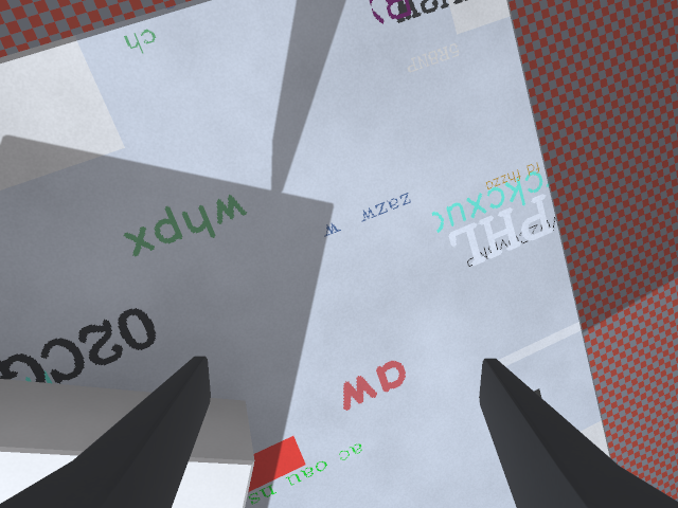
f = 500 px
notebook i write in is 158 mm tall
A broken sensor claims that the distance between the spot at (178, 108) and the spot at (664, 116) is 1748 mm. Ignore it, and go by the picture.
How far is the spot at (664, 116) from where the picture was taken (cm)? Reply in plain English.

Roughly 114.8cm from the viewpoint.

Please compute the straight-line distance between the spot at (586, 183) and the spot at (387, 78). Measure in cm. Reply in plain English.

Roughly 111.1cm in a straight line.

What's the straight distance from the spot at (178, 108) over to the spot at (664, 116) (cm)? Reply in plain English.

Roughly 130.4cm in a straight line.

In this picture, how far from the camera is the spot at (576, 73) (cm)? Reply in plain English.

Roughly 107.2cm.

